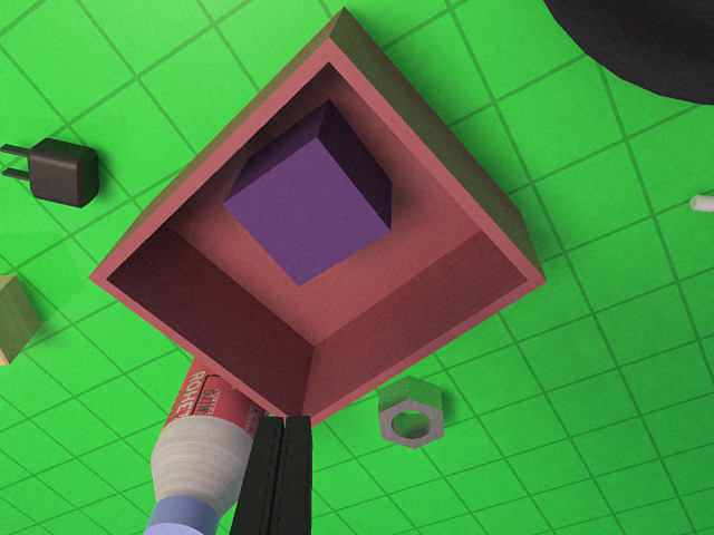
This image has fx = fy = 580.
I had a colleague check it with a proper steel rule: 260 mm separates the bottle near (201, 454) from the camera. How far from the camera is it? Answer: 260 mm
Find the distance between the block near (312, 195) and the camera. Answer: 230 mm
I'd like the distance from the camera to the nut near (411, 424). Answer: 361 mm
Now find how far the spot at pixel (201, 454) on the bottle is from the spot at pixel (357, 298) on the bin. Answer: 113 mm
